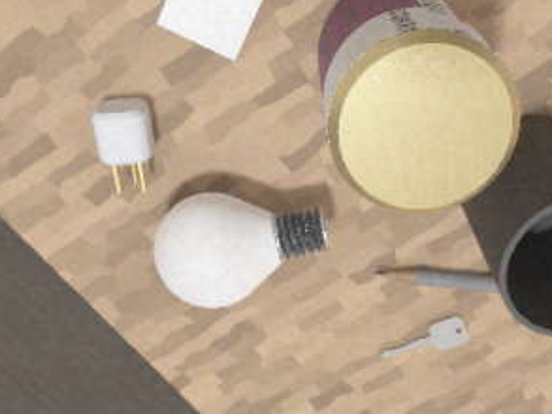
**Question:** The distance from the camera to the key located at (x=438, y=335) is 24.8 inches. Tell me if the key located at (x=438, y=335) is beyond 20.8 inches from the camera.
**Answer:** Yep.

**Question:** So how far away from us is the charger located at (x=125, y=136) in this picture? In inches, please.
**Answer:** 20.7 inches.

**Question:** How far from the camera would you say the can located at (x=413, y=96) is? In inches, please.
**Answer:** 15.6 inches.

